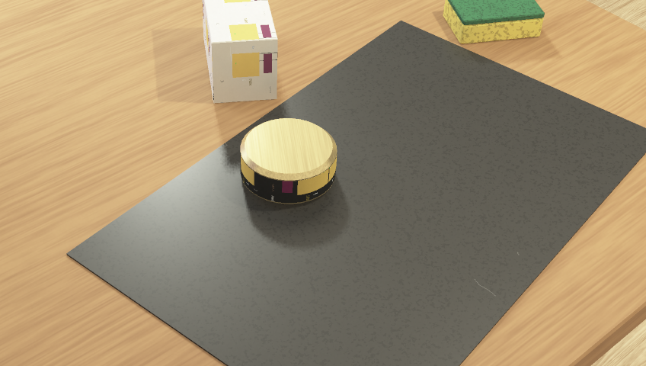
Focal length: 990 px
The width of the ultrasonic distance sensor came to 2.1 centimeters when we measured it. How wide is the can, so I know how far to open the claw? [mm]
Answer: 83
